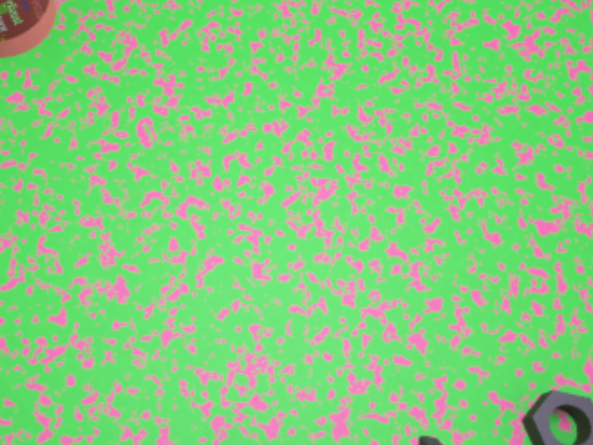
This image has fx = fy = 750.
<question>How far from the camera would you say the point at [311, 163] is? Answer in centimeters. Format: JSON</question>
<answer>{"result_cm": 37.8}</answer>
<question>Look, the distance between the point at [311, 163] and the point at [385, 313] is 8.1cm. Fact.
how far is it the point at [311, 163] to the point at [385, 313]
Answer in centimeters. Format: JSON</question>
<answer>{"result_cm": 8.1}</answer>
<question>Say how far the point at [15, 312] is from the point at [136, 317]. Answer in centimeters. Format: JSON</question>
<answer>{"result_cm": 5.7}</answer>
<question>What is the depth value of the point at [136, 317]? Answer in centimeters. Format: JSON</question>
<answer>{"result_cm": 34.2}</answer>
